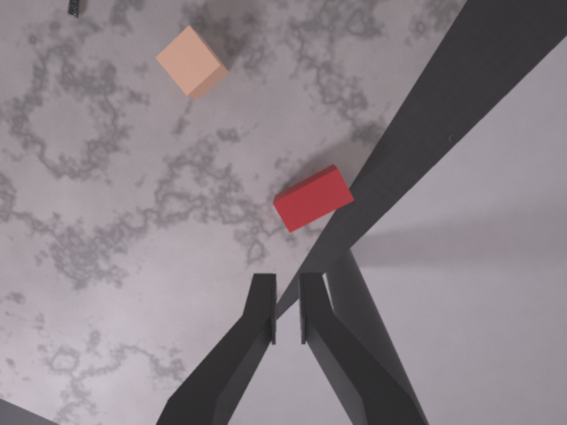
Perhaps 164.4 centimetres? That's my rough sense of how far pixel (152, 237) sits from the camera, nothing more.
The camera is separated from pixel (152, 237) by 22.4 centimetres.
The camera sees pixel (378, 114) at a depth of 19.9 centimetres.
